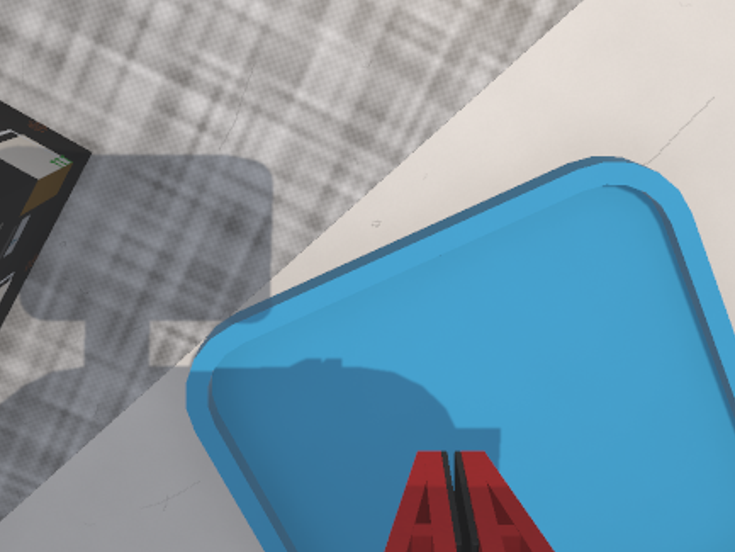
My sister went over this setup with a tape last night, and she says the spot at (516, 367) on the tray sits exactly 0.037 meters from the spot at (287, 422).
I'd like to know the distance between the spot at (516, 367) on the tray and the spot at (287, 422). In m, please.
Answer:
0.037 meters
